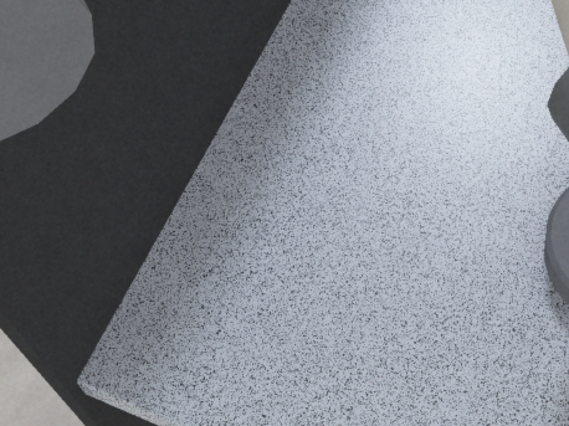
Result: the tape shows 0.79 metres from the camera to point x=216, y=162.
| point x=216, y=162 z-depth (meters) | 0.79 |
